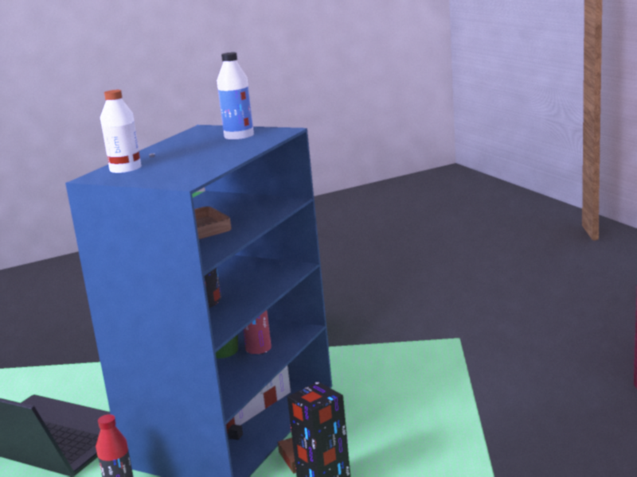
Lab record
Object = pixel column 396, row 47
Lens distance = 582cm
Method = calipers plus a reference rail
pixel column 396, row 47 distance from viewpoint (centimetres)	582
